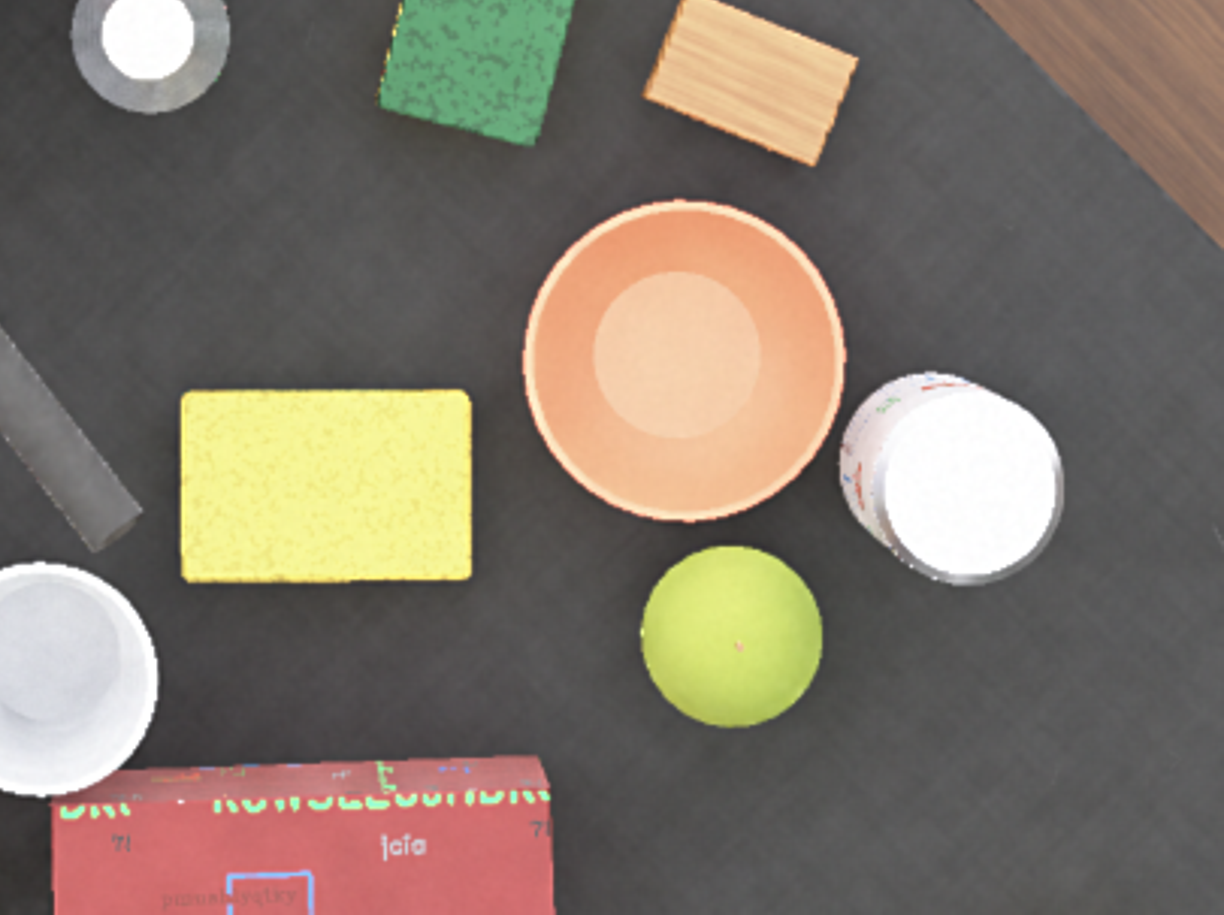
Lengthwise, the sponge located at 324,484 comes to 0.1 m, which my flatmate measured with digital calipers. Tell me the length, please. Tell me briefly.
The longest visible dimension of the sponge located at 324,484 is 0.1 m.
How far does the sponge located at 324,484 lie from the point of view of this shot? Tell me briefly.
The sponge located at 324,484 sits 2.1 m from the camera.
